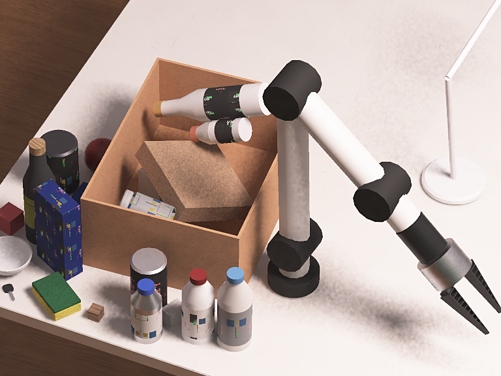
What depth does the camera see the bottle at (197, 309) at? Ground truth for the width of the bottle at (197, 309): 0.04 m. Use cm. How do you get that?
Actual size ≈ 4.0 cm (as stated)
Edges: (181, 306), (214, 306)
Size in the image = 214 - 181 = 33 px
Focal length ≈ 2790 px
Distance = focal length · actual size / size in the image = 2790 · 4.0 / 33 = 338.2 cm
